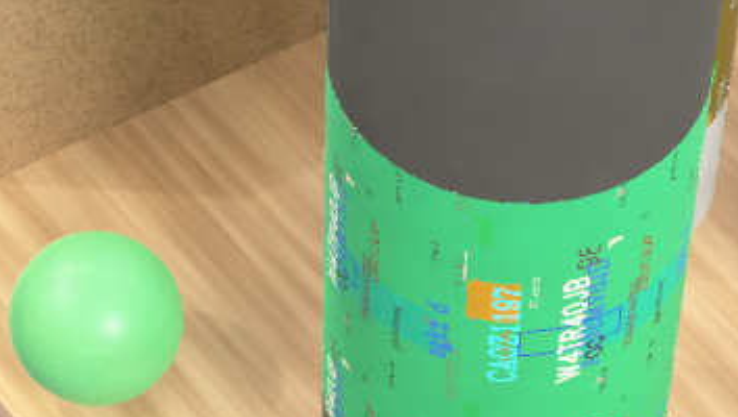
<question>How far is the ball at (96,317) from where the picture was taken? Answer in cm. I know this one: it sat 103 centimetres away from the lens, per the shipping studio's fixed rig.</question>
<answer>I'll go with the given 103 centimetres.</answer>
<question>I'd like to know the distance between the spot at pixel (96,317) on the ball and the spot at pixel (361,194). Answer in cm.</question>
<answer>It comes to 14.1 centimetres.</answer>
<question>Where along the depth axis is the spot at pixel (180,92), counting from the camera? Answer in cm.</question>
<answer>The depth is 113.1 centimetres.</answer>
